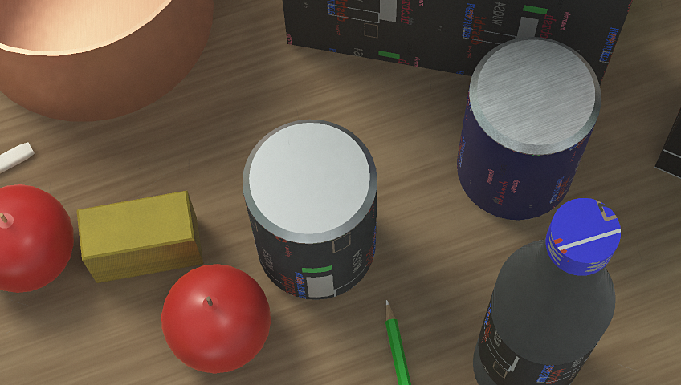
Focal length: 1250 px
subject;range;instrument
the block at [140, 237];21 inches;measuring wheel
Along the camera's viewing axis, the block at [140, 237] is 21 inches out.
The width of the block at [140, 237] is 2 inches.
